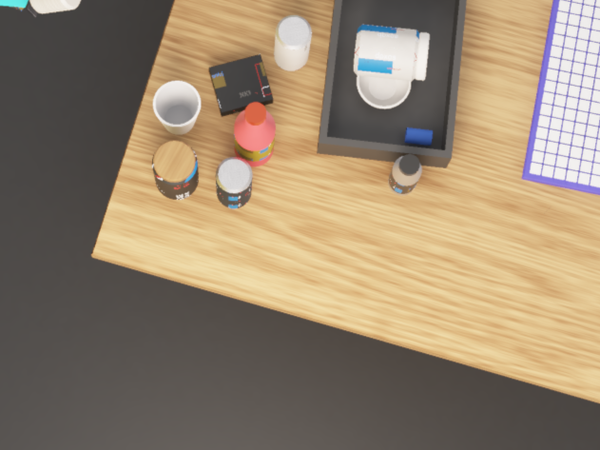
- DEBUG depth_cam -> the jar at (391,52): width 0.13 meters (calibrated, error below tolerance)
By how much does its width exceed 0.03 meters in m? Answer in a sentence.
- It works out to 0.1 meters.
